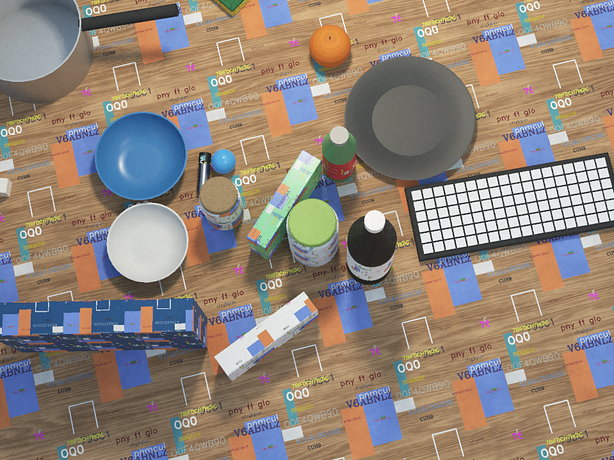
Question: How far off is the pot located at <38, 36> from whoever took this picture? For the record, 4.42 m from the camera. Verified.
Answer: According to the information above, 4.42 m.

